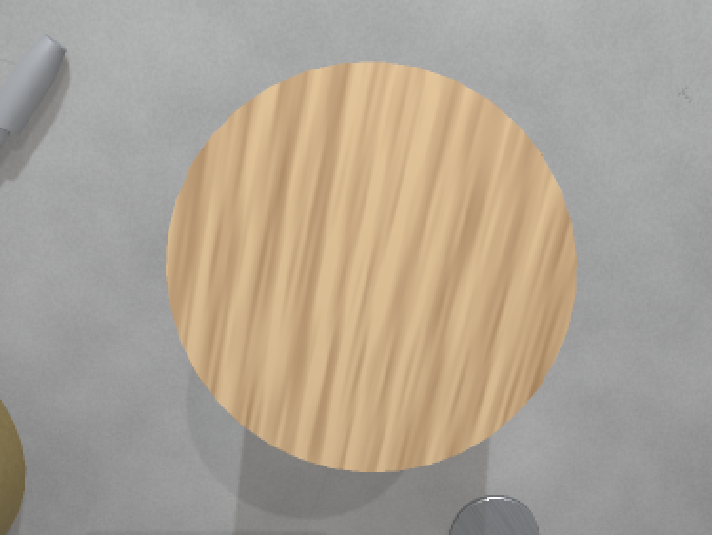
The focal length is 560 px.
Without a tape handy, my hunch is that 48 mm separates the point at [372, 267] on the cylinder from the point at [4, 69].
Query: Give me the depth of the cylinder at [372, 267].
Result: approximately 82 mm
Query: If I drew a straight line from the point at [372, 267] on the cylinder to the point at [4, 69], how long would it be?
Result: approximately 112 mm
